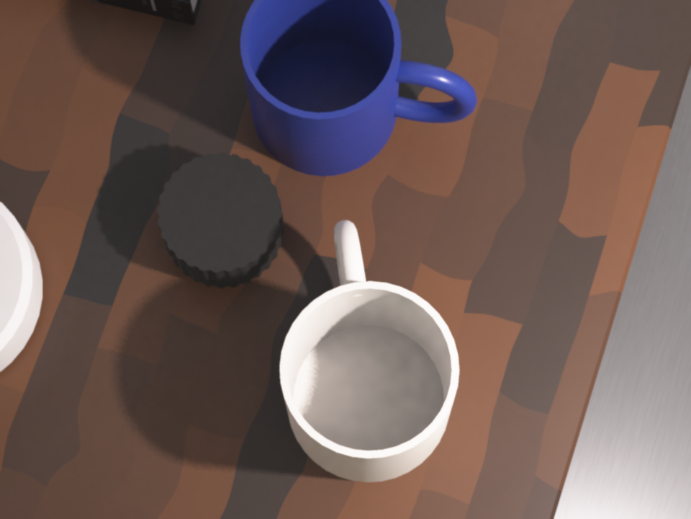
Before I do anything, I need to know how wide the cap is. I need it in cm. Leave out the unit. 5.6
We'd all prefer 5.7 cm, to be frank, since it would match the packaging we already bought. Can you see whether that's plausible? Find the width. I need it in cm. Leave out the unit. 5.6
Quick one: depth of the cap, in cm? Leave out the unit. 84.9
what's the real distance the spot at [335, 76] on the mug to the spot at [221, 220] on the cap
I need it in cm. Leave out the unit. 9.8
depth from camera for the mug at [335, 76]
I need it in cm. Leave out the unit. 89.4
